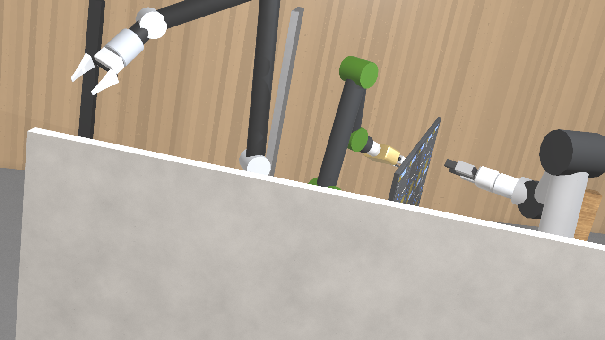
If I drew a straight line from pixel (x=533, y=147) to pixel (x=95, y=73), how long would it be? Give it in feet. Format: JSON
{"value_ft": 10.5}
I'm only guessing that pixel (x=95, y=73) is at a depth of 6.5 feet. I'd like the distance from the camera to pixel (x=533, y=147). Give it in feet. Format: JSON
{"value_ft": 16.3}
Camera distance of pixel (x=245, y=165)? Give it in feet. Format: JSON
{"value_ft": 6.3}
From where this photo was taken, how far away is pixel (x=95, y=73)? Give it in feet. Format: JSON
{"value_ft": 11.3}
